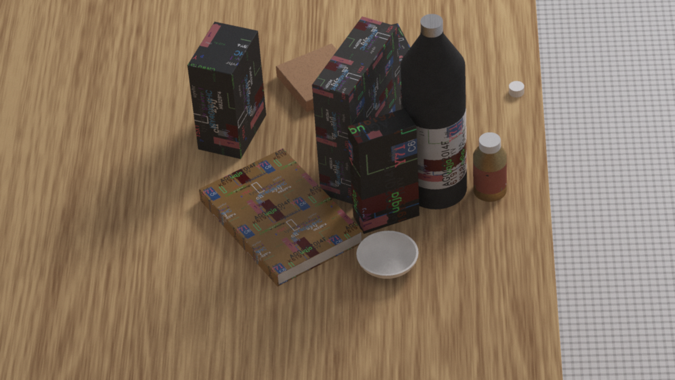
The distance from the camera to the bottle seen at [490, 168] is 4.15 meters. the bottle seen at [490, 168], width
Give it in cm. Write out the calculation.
Distance from the camera ≈ 415.0 cm (your figure)
Edges: (473, 167), (506, 167)
Size in pixels = 506 − 473 = 33 px
Focal length ≈ 2260 px
Real size = distance from the camera × size in pixels / focal length = 415.0 × 33 / 2260 = 6.1 cm
